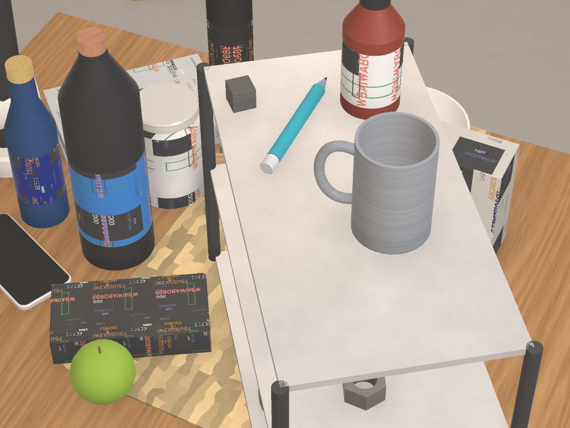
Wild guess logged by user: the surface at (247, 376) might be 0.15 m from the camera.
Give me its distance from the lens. around 1.47 m
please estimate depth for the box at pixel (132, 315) around 1.49 m
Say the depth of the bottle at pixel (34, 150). around 1.56 m
